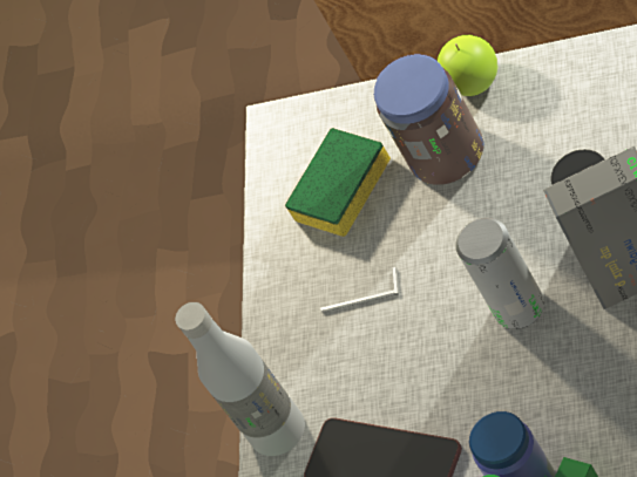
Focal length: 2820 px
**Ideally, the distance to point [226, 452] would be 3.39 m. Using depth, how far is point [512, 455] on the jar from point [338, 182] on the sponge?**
0.45 m

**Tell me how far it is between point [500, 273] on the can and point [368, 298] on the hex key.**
0.21 m

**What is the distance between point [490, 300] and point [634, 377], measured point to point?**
0.16 m

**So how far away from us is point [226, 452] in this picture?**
3.83 m

